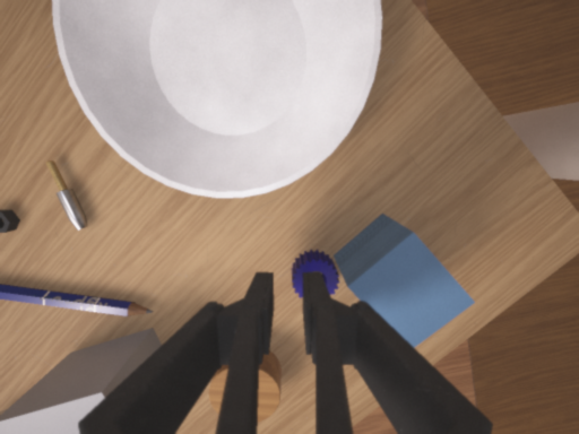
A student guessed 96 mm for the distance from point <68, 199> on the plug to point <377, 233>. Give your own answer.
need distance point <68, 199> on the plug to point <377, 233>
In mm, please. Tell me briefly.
roughly 180 mm
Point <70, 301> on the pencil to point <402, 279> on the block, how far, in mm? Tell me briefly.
Roughly 199 mm.
